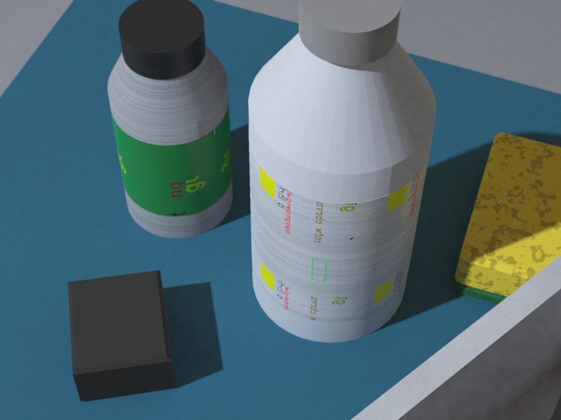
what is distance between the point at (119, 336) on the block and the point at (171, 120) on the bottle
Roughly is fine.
About 8 centimetres
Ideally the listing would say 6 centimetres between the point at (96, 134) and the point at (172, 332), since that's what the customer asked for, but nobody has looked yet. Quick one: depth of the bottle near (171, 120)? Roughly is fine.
About 38 centimetres
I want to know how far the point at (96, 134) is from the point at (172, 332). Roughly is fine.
About 11 centimetres
